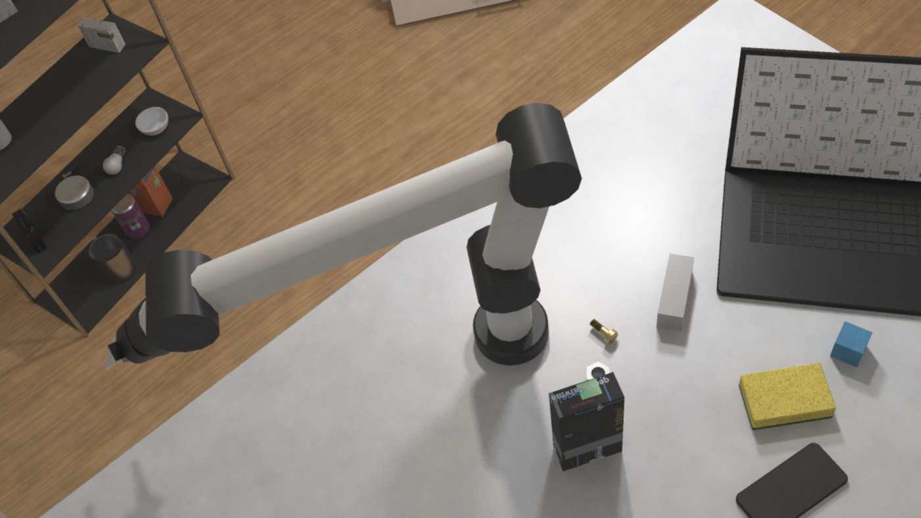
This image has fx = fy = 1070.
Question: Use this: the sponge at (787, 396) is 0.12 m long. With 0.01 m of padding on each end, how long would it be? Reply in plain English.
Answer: That comes to 0.14 m.

